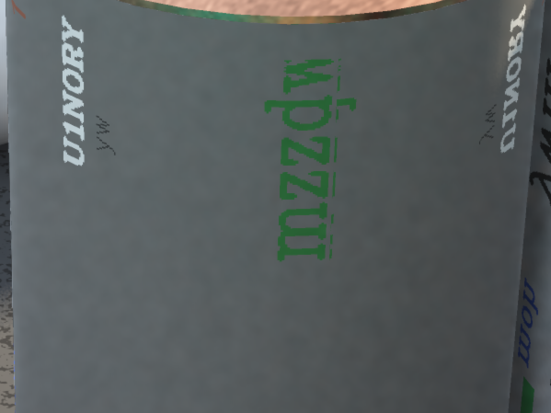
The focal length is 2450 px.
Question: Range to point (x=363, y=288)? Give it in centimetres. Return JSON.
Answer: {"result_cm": 32.1}

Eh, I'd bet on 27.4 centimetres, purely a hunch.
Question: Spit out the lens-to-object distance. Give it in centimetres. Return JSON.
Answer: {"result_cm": 32.1}

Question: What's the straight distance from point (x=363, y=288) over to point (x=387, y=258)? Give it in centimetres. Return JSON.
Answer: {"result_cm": 0.5}

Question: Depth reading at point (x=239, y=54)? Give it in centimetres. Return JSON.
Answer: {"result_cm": 30.3}

